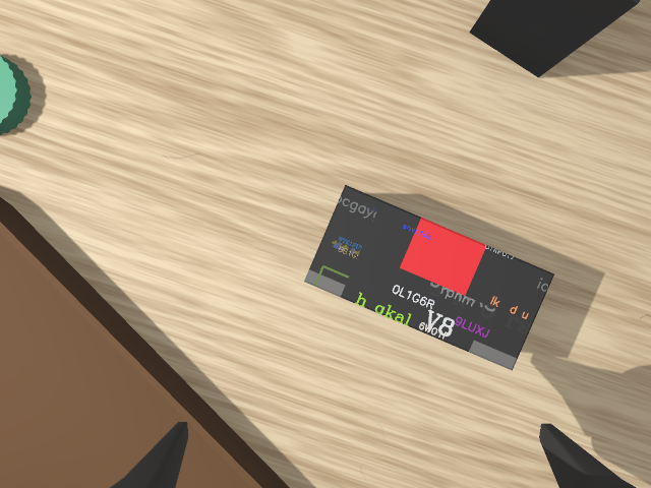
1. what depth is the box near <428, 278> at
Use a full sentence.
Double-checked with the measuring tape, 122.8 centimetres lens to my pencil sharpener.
The z-distance from the camera to the box near <428, 278> is 24.7 centimetres.
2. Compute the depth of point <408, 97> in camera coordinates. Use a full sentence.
Point <408, 97> sits 29.7 centimetres from the camera.
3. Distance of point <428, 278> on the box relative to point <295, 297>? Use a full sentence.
Point <428, 278> on the box and point <295, 297> are 7.9 centimetres apart.
